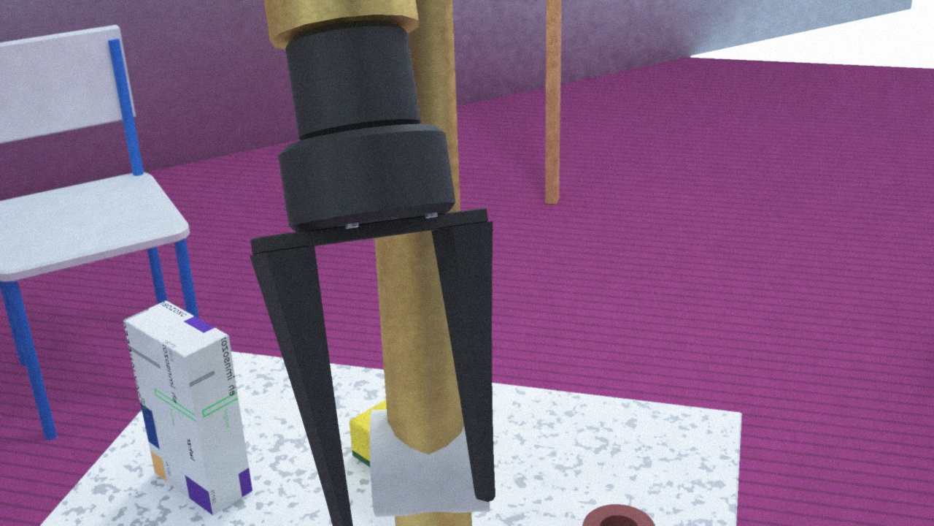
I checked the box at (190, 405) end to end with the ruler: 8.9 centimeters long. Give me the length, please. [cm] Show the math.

Physical size ≈ 8.9 cm (from the question)
So the length is 8.9 cm.
